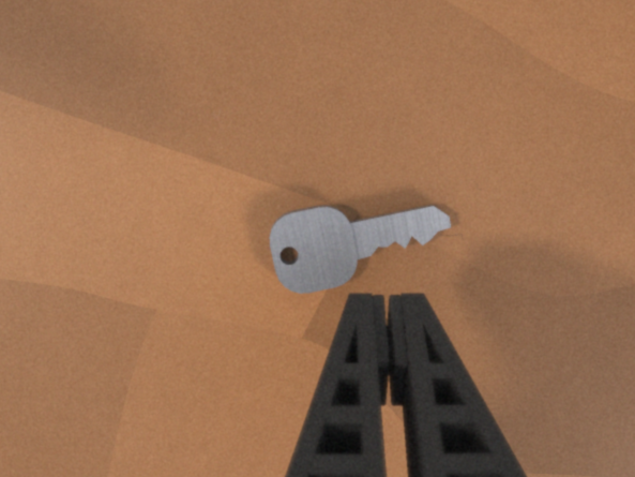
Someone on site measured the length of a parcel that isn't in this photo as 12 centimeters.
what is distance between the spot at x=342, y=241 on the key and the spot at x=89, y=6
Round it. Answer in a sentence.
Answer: They're about 7 centimeters apart.
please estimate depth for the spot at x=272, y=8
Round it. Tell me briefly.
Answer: About 15 centimeters.
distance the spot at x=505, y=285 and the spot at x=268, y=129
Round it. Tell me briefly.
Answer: Looks like 6 centimeters.
